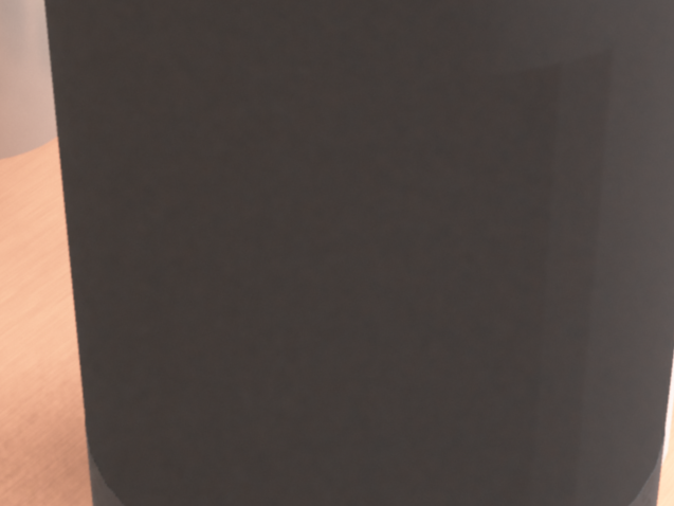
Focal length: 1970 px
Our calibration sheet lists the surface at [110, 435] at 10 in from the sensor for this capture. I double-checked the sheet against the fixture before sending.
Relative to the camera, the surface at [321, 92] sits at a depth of 8 in.
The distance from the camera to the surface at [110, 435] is 10 in.
